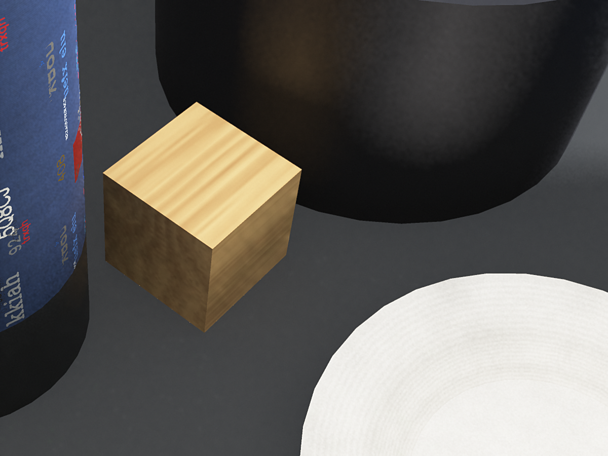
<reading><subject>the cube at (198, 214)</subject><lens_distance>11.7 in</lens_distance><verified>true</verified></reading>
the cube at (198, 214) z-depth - 11.7 in
